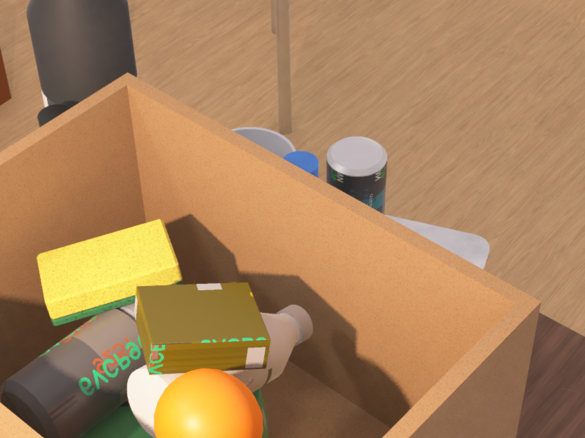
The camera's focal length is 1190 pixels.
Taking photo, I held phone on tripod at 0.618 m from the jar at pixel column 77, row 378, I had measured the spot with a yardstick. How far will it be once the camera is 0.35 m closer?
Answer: 0.268 m
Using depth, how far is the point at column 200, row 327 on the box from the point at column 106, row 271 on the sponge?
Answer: 0.088 m
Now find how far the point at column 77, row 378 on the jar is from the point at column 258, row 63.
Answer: 1.407 m
